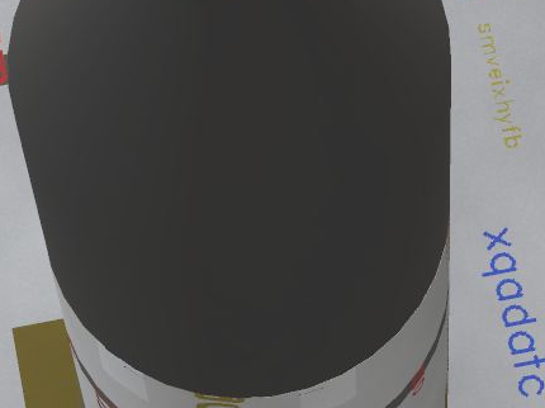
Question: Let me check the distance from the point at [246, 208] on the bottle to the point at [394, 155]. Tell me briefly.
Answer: Close to 0.032 metres.

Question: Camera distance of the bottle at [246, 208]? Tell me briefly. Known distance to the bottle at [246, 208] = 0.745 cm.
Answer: That 0.745 cm doesn't fit this picture. I'd estimate 0.745 metres.

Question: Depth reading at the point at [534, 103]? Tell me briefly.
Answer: 1.018 metres.

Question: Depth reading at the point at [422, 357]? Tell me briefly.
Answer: I'd say 0.865 metres.

